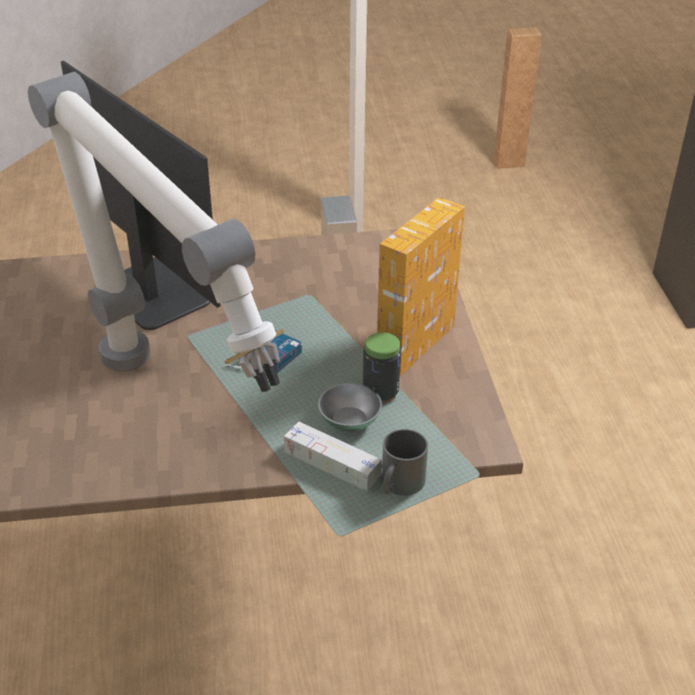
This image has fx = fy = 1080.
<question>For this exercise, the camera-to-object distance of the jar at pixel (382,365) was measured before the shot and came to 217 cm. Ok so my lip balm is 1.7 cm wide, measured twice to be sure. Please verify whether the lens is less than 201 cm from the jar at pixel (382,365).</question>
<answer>no</answer>
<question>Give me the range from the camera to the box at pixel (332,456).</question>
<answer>207 cm</answer>
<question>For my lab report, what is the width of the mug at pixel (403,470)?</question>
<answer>8 cm</answer>
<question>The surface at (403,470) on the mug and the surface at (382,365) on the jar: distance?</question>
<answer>26 cm</answer>
